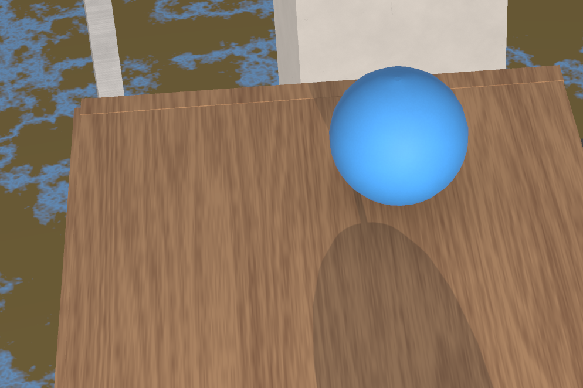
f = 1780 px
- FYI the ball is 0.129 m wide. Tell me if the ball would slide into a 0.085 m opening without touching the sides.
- No.
